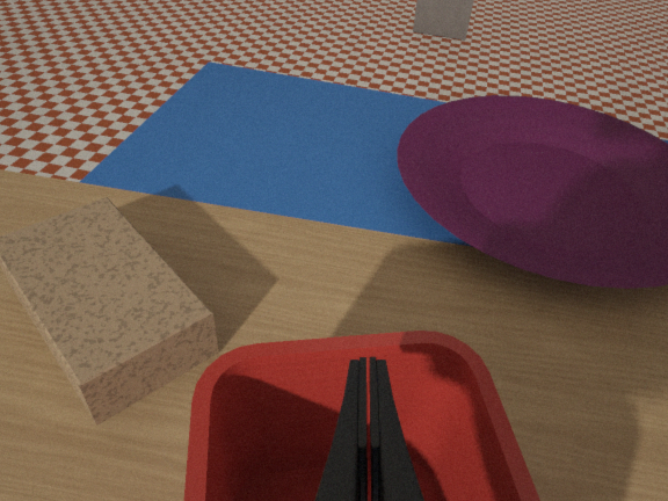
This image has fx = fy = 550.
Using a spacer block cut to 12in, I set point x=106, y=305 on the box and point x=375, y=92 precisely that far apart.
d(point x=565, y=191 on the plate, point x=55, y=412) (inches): 12.5
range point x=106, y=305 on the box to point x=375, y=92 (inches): 12
